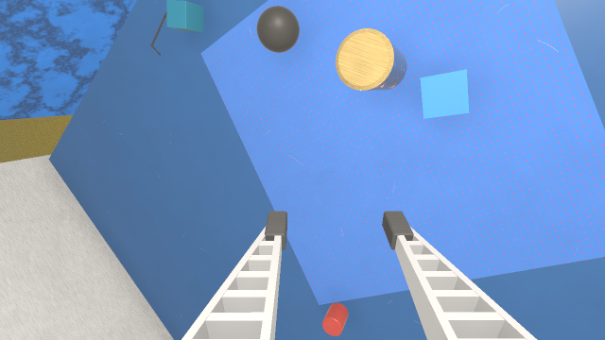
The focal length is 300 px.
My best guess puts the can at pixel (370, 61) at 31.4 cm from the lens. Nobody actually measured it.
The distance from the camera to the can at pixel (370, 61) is 26.8 cm.
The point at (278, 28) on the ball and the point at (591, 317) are 51.9 cm apart.
